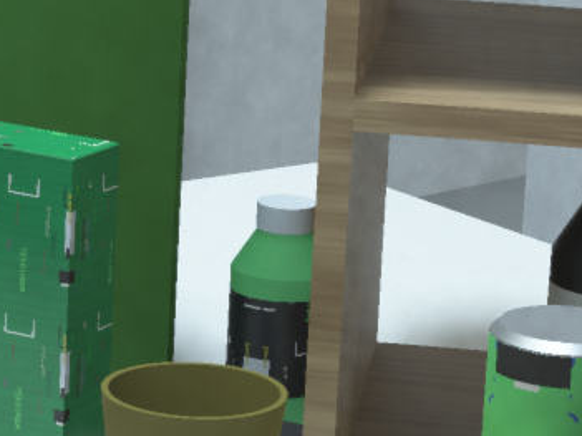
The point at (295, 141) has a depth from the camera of 5.53 m.
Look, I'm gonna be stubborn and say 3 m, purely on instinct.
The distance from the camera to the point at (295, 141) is 5.53 m.
